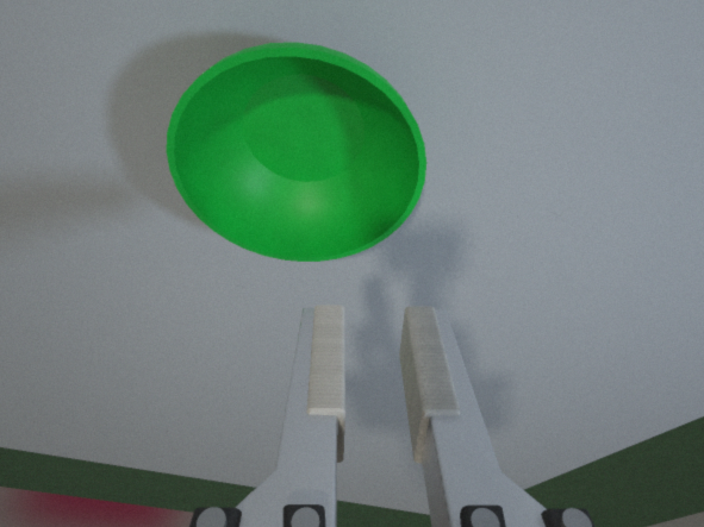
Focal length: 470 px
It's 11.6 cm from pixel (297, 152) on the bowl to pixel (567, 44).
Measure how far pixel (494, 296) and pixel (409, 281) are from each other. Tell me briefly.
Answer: 5.6 cm
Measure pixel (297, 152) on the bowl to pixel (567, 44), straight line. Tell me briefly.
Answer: Using the given value, 11.6 cm.
